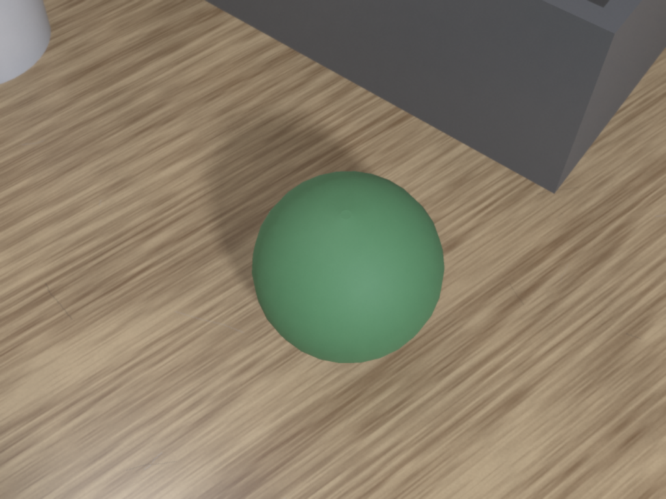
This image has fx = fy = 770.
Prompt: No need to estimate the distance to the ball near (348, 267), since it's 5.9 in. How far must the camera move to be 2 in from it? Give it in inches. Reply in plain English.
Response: Going by the figure you gave, it's 3.9 in.

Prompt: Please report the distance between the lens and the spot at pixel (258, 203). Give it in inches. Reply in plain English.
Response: 8.1 in.

